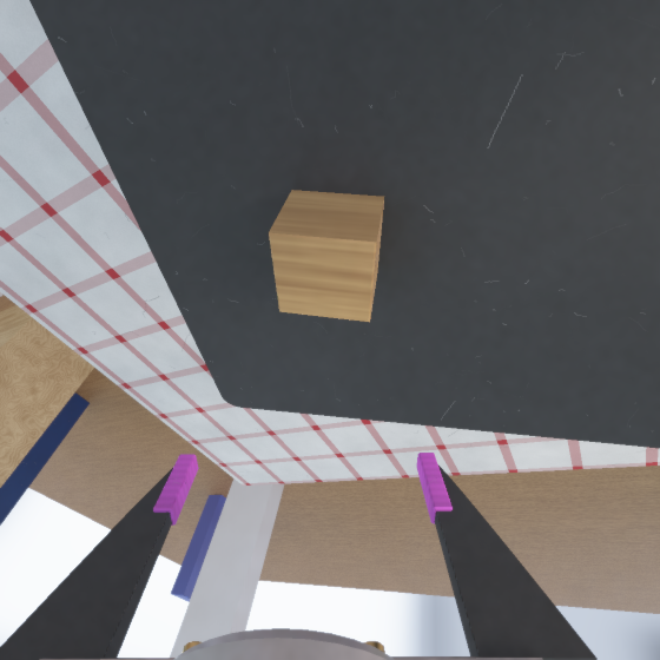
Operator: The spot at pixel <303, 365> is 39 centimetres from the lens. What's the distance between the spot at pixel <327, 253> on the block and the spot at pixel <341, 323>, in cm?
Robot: Straight line: 12.2 centimetres.
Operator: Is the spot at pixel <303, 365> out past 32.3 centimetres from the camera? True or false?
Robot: True.
